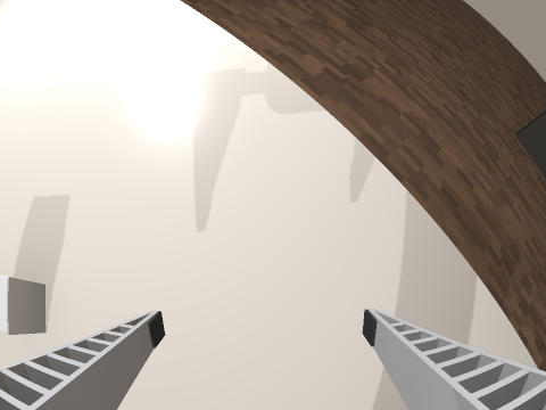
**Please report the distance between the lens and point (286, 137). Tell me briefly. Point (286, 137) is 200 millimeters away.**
The depth is 200 millimeters.

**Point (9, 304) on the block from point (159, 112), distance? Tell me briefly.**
Straight line: 172 millimeters.

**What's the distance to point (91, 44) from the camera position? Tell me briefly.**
214 millimeters from the camera.

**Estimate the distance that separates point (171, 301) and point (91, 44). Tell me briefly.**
It comes to 276 millimeters.

